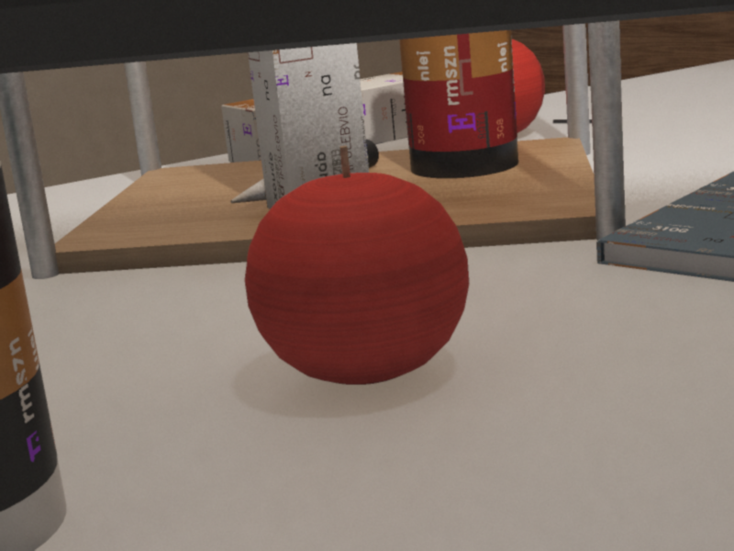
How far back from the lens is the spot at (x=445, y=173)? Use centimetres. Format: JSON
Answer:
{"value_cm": 62.6}
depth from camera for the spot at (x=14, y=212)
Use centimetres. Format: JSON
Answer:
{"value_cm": 70.2}
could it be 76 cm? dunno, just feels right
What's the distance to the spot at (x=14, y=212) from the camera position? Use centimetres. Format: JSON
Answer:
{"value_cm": 70.2}
